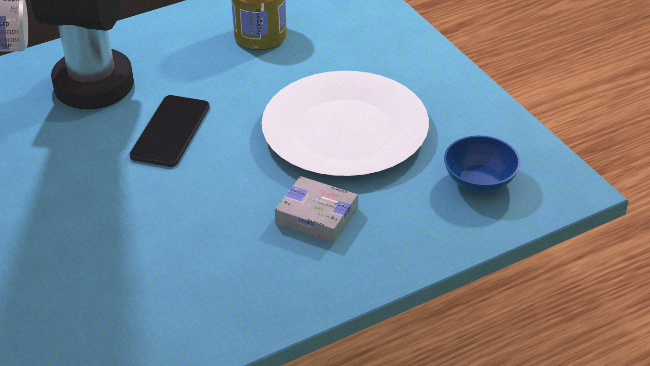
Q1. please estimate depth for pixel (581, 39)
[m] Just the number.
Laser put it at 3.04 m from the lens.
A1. 3.04

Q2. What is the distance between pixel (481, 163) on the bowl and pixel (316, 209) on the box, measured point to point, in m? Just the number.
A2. 0.26

